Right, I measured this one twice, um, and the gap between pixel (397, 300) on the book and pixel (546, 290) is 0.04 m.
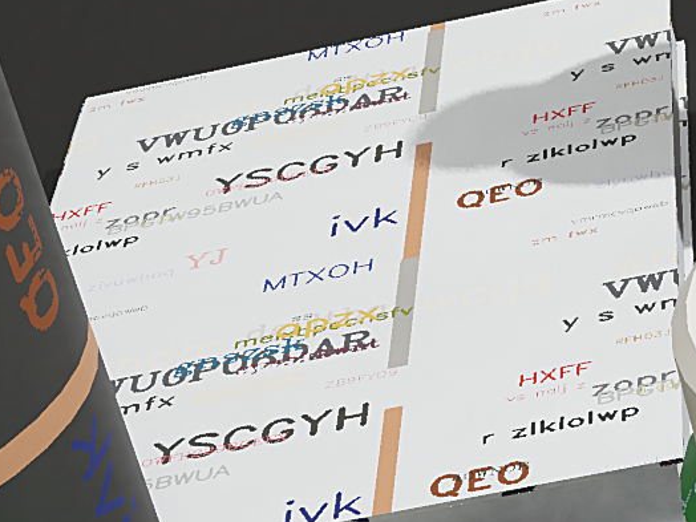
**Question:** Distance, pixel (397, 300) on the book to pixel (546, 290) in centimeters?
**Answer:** That's given as 4 centimeters.

